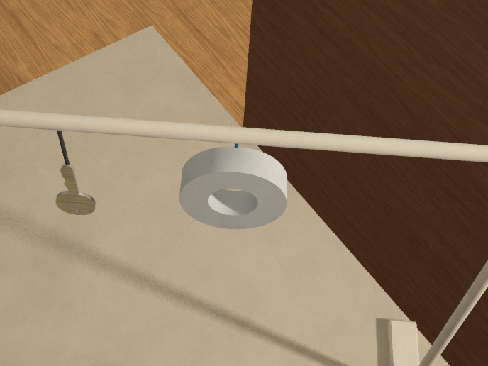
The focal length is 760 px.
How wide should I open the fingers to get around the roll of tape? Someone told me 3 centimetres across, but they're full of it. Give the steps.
Depth ≈ 47.0 cm
Opposite edges: (181, 185), (286, 189)
Size in the image = sqrt((286 - 181)^2 + (189 - 185)^2) = 105 px
Physical size = depth * size in the image / focal length = 47.0 * 105 / 760 = 6.5 cm
